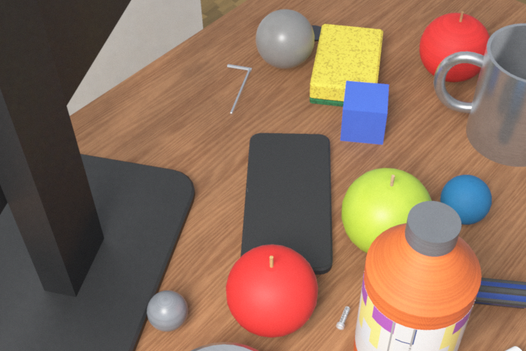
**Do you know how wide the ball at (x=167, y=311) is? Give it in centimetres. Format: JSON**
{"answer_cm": 2.8}

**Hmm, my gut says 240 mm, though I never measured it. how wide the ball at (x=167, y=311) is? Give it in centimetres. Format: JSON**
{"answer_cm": 2.8}

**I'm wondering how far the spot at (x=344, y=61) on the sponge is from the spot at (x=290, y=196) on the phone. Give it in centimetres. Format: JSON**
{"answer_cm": 16.1}

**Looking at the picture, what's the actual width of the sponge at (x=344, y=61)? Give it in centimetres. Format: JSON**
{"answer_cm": 6}

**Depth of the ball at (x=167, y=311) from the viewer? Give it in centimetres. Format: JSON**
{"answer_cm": 51.9}

